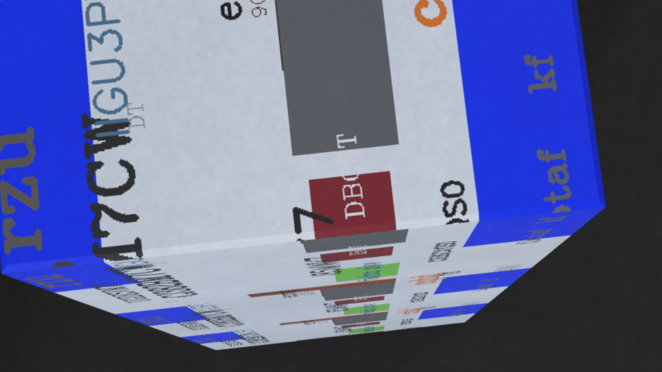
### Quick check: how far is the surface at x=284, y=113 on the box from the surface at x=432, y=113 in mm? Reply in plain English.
They're about 16 mm apart.

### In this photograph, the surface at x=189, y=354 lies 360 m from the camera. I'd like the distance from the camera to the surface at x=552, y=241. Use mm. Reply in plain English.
Estimated at 179 mm.

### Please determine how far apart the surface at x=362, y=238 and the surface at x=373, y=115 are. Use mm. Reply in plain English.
I'd say 14 mm.

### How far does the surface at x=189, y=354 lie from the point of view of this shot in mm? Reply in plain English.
I think there's been a mix-up: it looks like 363 mm, not 360 m.

